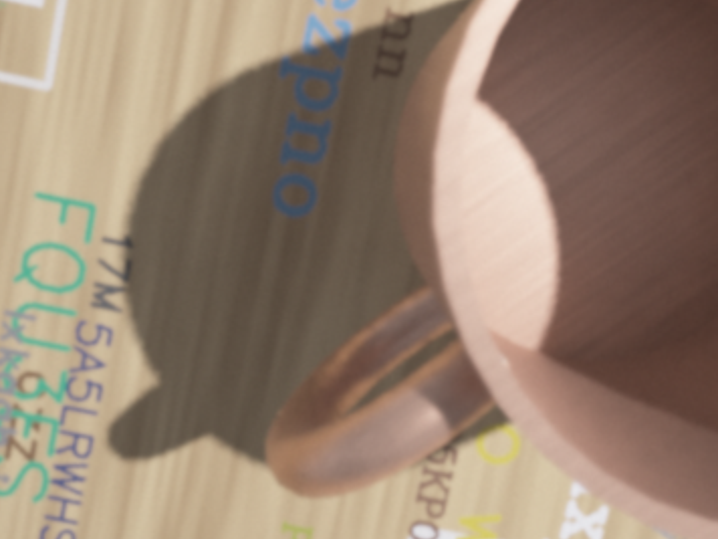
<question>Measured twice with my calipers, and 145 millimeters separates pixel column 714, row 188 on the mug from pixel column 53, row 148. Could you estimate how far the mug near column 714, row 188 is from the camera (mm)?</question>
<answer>207 millimeters</answer>
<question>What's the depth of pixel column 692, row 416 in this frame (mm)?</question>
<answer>166 millimeters</answer>
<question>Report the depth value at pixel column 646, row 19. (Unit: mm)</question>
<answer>202 millimeters</answer>
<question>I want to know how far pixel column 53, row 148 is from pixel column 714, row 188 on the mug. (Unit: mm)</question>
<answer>145 millimeters</answer>
